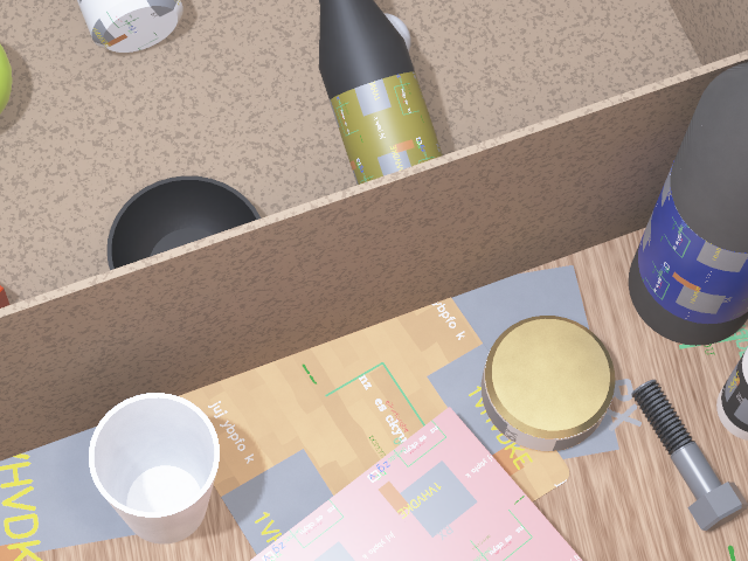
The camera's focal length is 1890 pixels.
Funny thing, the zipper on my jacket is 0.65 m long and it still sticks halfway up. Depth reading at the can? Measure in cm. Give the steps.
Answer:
Actual size ~ 8.5 cm
Edge pixels: (482, 383), (614, 383)
Apparent size = 614 - 482 = 132 px
Depth = focal length * actual size / apparent size = 1890 * 8.5 / 132 = 121.7 cm
